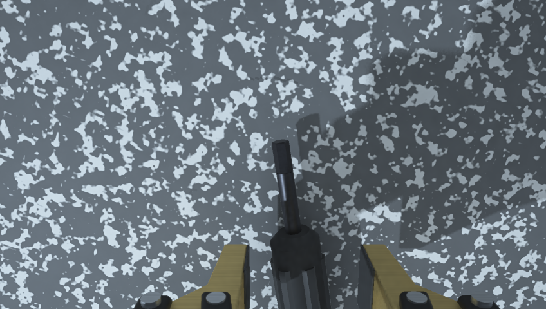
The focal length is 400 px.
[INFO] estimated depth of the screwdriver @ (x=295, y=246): 126 millimetres
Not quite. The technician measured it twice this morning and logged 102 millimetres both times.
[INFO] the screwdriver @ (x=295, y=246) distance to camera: 102 millimetres
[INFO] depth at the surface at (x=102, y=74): 104 millimetres
